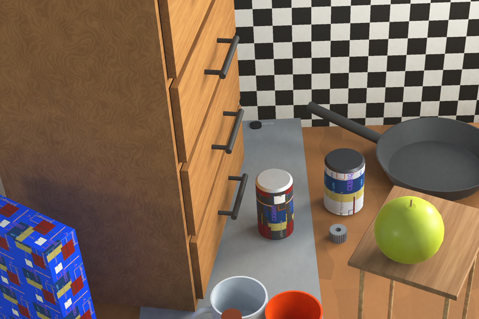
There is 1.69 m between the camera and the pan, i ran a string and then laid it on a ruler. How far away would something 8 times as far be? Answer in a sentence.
It works out to 13.52 m.
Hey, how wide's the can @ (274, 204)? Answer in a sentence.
The true width of the can @ (274, 204) is 0.06 m.
